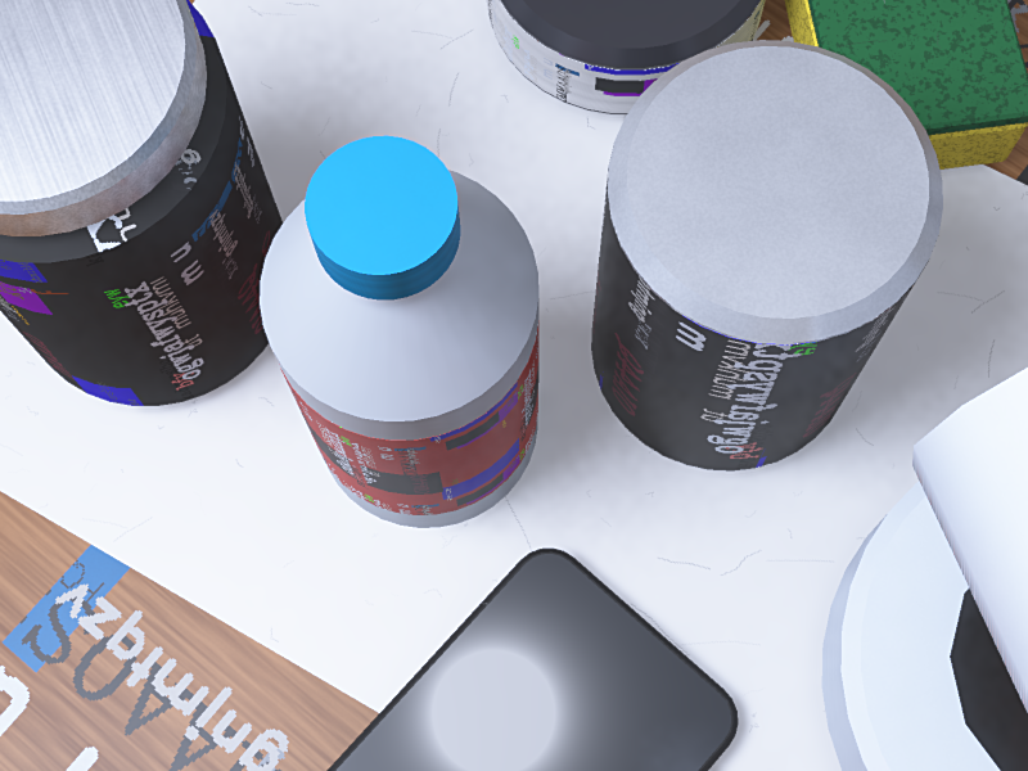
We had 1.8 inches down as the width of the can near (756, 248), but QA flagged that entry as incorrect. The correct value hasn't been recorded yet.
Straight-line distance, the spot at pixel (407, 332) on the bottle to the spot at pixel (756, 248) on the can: 3 inches.
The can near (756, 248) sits 13 inches from the camera.
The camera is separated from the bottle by 12.5 inches.
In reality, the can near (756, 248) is 2.9 inches wide.
